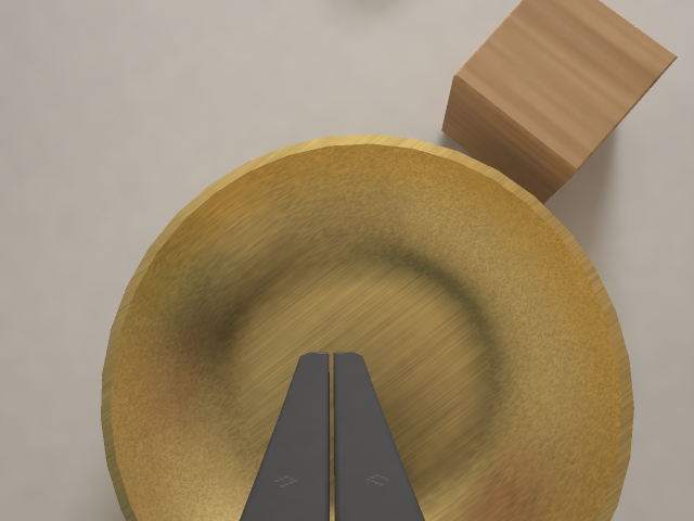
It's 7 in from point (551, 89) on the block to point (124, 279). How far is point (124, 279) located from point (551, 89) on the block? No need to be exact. You said it's 7 in.
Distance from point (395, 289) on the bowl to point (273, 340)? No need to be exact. 2 in
